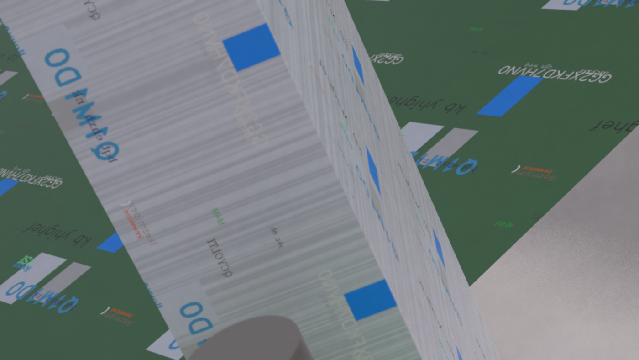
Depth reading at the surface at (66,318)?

In camera coordinates, the surface at (66,318) has a depth of 2201 mm.

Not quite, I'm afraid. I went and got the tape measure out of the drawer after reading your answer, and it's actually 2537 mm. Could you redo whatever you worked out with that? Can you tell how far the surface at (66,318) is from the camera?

Measured from the camera, the surface at (66,318) is 2537 mm away.

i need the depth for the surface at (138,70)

The surface at (138,70) has a depth from the camera of 466 mm.

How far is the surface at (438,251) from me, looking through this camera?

Measured from the camera, the surface at (438,251) is 683 mm away.

